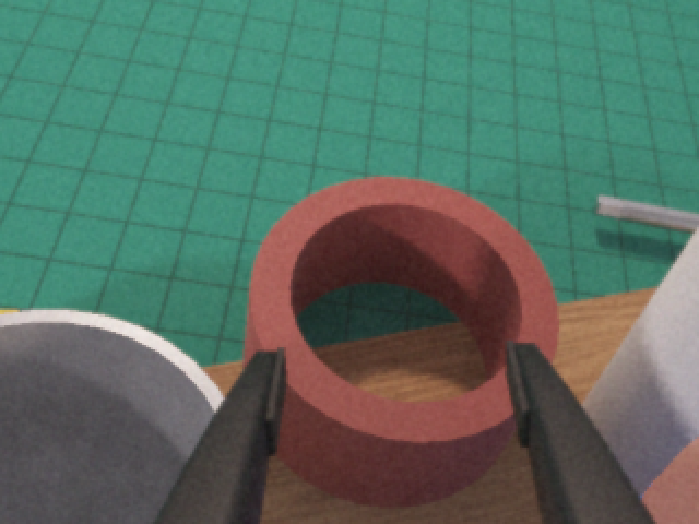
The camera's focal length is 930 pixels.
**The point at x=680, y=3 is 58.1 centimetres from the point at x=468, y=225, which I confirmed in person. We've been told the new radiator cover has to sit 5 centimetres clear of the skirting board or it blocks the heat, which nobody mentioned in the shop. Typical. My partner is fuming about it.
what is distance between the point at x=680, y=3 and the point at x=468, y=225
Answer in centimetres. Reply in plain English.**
Straight line: 58.1 centimetres.

